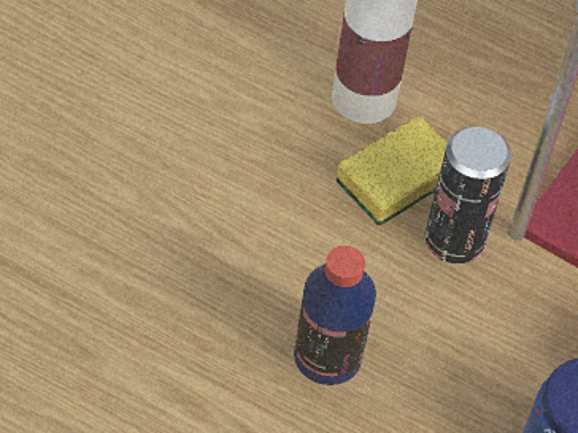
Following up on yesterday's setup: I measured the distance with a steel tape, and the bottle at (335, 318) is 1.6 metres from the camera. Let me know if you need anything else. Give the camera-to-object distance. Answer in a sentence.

That's 1.6 metres.

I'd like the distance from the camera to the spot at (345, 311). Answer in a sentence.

The camera is 1.6 metres from the spot at (345, 311).

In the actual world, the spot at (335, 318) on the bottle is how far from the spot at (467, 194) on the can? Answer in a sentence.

I get 0.18 metres.

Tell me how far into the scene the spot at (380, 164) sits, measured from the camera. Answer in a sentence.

It's 1.81 metres away.

